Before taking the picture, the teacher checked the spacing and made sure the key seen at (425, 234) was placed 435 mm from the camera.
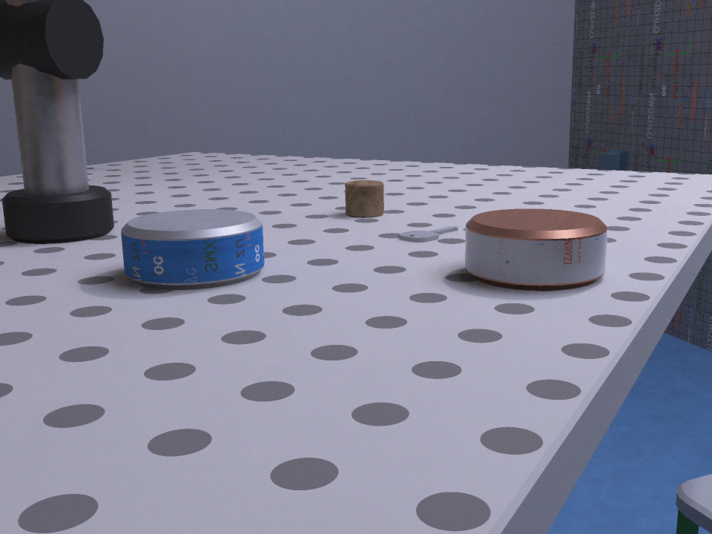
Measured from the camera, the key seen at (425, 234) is 435 mm away.
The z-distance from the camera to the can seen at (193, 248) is 334 mm.
